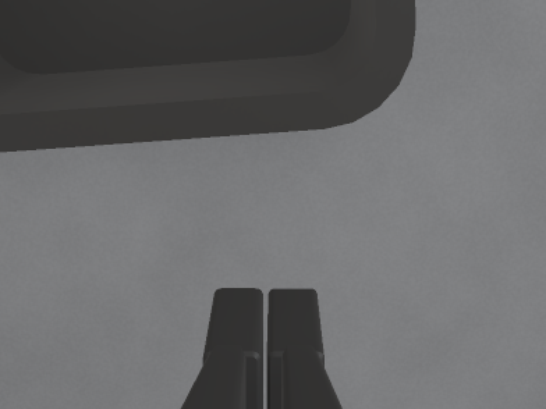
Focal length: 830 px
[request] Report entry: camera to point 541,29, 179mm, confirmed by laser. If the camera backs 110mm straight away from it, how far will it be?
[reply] 289mm
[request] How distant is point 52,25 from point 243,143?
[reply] Roughly 48mm
